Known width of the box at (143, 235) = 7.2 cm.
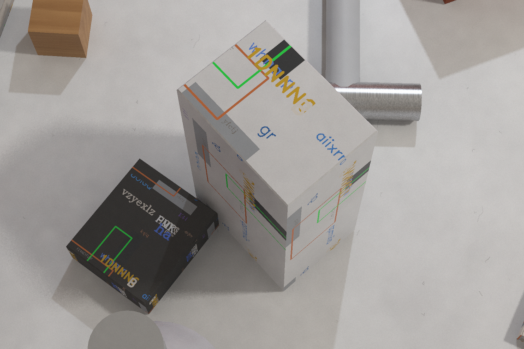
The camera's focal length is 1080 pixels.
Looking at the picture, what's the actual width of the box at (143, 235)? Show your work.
True size: about 7.2 cm (as stated)
There's nothing to calculate: the width is 7.2 cm.
